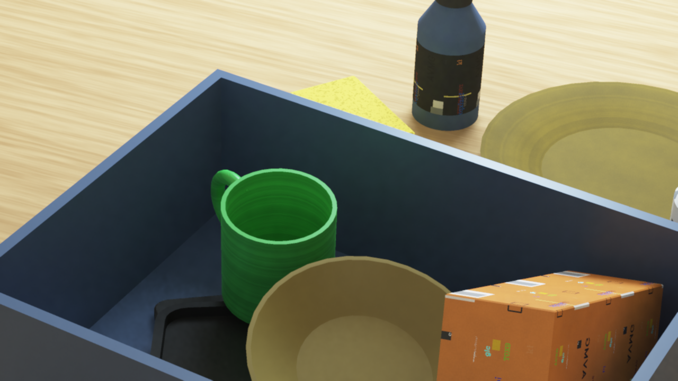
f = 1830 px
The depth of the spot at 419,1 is 167.1 centimetres.
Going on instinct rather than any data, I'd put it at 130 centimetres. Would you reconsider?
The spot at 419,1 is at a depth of 167.1 centimetres.
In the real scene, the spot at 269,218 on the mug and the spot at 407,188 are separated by 10 centimetres, point to point.
